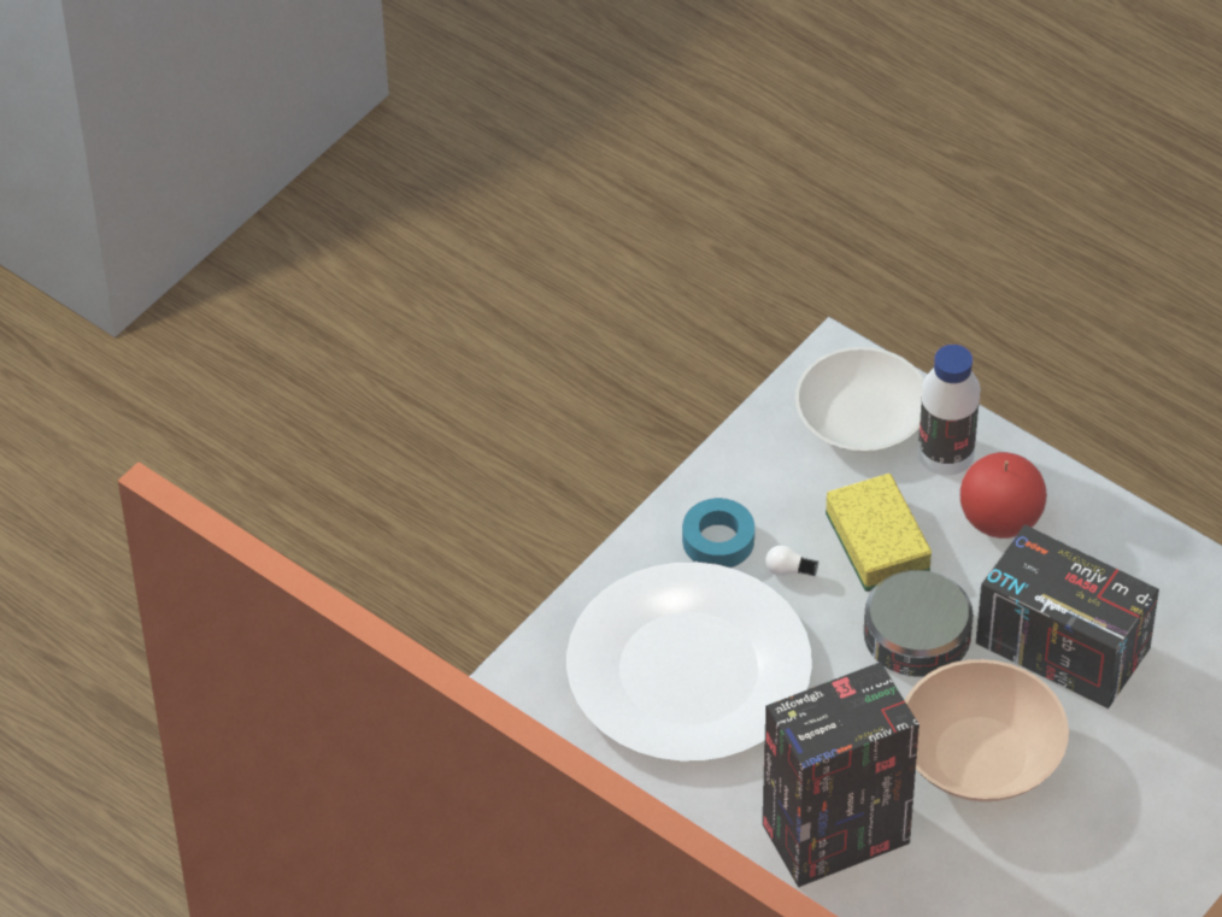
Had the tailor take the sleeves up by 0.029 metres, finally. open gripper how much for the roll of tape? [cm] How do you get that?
Depth ≈ 340.1 cm
Endpoints: (682, 533), (753, 533)
Apparent size = 753 - 682 = 71 px
Focal length ≈ 4260 px
Physical size = depth · apparent size / focal length = 340.1 · 71 / 4260 = 5.7 cm
